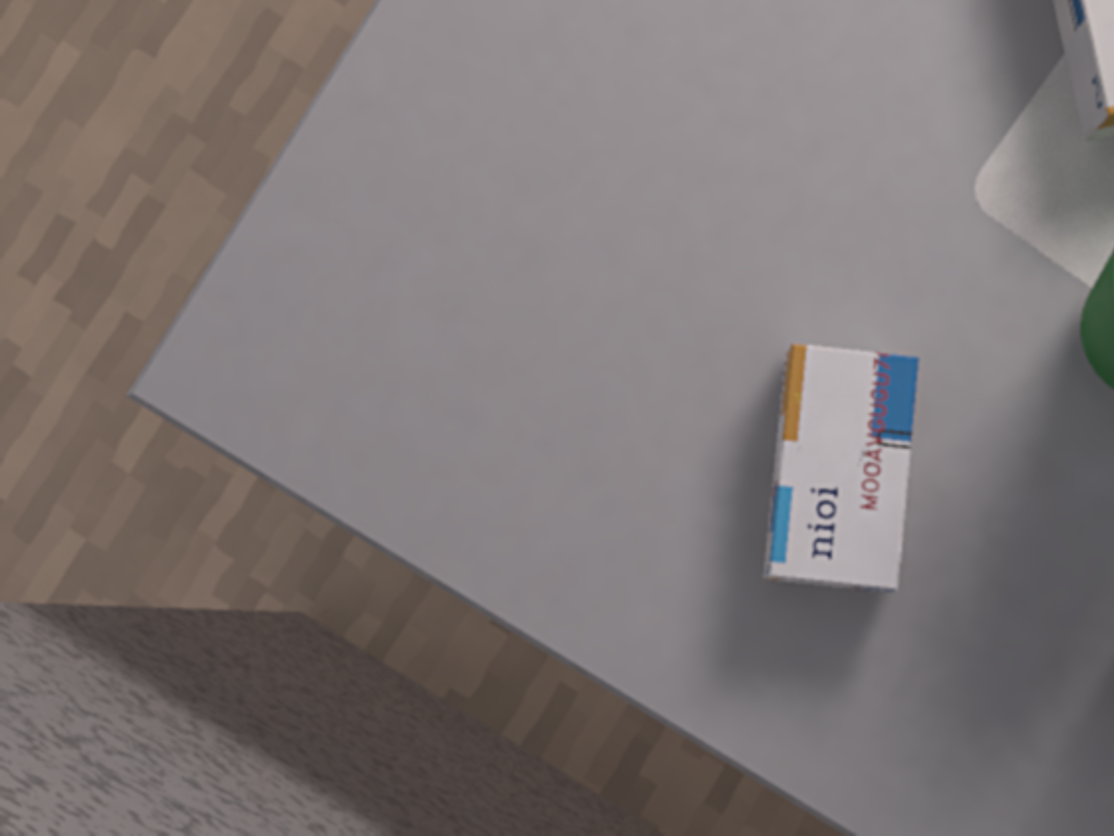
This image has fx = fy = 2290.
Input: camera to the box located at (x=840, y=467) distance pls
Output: About 72.2 cm.
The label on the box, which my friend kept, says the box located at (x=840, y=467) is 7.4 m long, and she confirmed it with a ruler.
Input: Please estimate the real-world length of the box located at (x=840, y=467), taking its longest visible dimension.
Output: I think there's been a mix-up: it looks like 7.4 cm, not 7.4 m.
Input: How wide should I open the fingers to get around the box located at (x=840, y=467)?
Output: About 4.2 cm.
